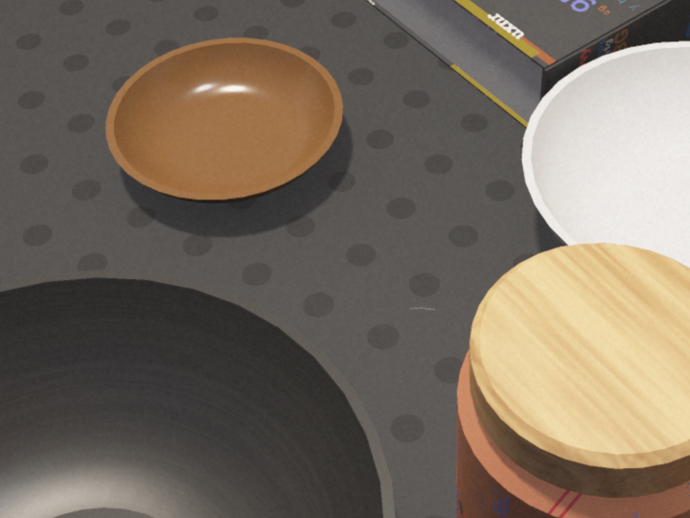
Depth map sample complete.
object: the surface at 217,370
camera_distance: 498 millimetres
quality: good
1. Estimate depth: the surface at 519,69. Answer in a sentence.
It's 612 millimetres away.
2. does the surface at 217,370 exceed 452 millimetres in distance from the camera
yes
